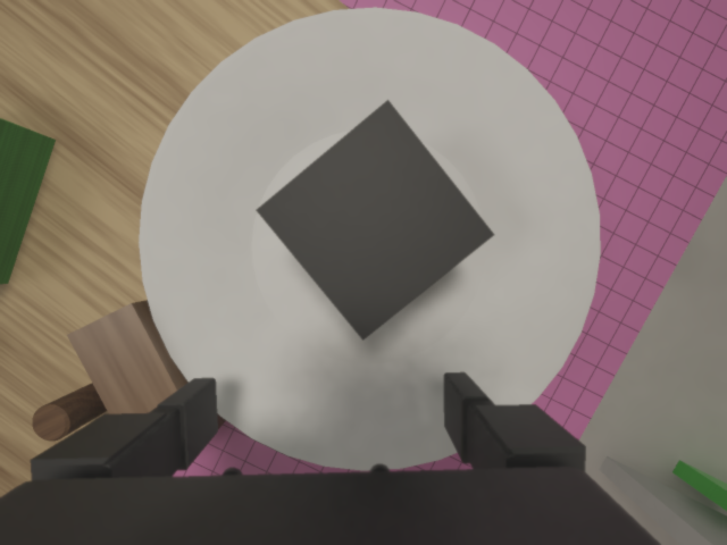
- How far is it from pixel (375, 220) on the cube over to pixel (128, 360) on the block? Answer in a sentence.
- The 3D distance between pixel (375, 220) on the cube and pixel (128, 360) on the block comes to 13.5 cm.
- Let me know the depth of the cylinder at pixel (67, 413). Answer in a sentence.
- In camera coordinates, the cylinder at pixel (67, 413) has a depth of 14.6 cm.
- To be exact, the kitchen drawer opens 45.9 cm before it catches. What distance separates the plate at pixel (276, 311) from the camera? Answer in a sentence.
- The range from the camera to the plate at pixel (276, 311) is 17.5 cm.
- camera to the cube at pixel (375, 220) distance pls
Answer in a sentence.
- The z-distance from the camera to the cube at pixel (375, 220) is 11.3 cm.
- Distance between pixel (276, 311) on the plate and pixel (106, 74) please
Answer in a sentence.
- The straight-line distance between pixel (276, 311) on the plate and pixel (106, 74) is 15.7 cm.
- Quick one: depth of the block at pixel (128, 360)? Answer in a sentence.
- The depth of the block at pixel (128, 360) is 15.1 cm.
